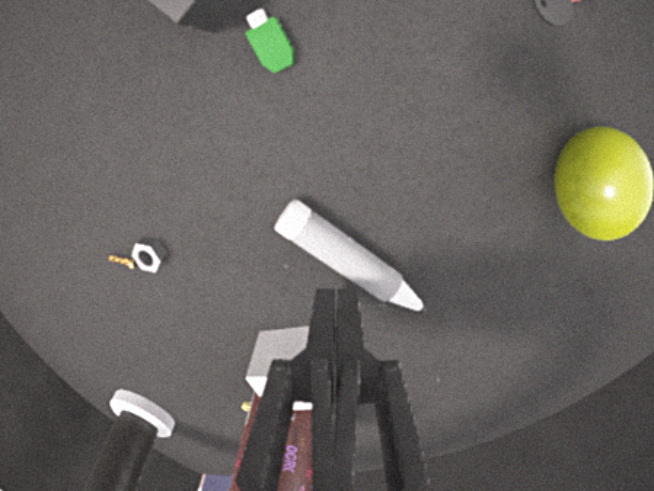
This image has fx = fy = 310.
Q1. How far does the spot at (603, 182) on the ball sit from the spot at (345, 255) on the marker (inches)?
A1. 5 in.

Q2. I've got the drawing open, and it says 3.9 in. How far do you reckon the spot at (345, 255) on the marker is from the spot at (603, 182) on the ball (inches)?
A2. 3.9 in.

